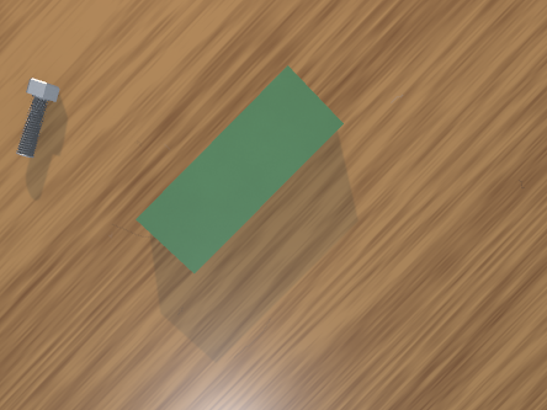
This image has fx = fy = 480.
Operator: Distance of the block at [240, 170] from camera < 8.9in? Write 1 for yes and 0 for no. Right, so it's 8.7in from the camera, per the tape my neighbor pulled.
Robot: 1
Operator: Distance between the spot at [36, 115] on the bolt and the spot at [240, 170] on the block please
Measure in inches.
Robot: It comes to 3.9in.
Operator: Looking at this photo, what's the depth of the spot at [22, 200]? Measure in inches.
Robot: That's 9.5in.
